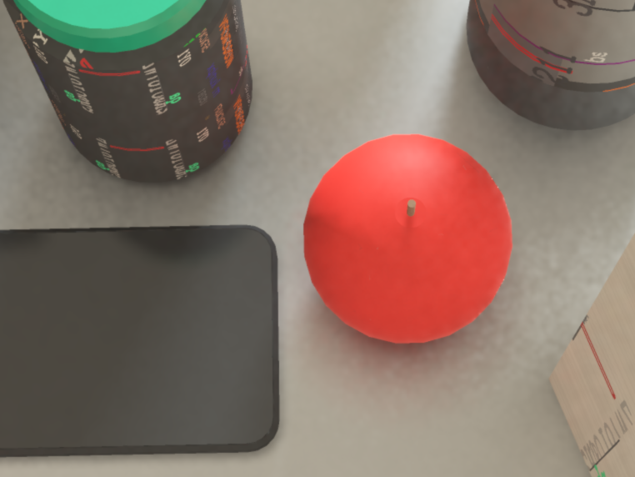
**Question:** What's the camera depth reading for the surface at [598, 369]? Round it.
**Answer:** 52 centimetres

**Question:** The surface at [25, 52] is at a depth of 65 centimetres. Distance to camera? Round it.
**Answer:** 65 centimetres

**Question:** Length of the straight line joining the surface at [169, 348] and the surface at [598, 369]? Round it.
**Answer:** 16 centimetres

